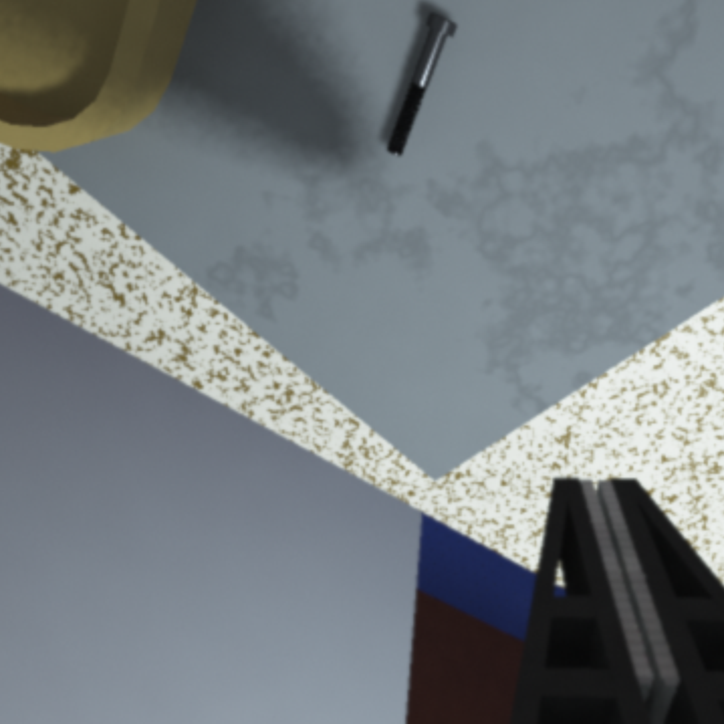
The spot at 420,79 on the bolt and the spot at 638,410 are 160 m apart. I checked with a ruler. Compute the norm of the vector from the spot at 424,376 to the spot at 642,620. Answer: About 153 mm
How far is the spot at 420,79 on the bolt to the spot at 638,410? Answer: I think there's been a mix-up: it looks like 161 mm, not 160 m.
